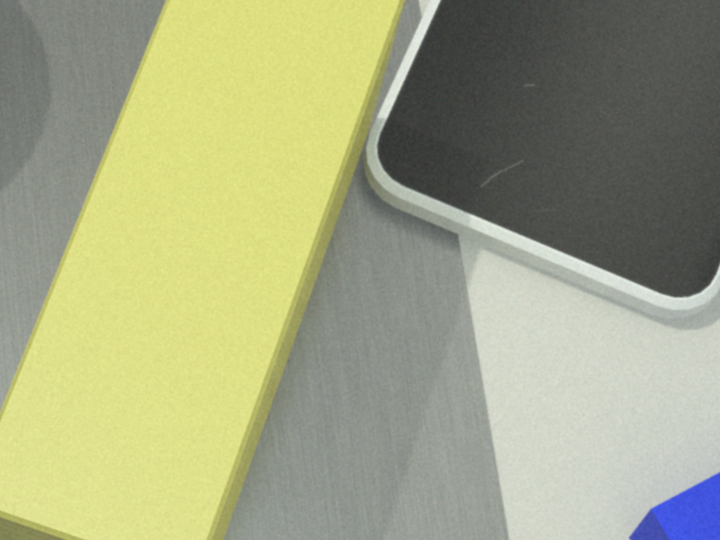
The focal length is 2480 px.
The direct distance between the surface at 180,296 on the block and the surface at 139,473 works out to 3.3 centimeters.
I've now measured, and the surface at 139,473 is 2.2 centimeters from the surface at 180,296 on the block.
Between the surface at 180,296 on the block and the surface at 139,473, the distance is 2.2 centimeters.
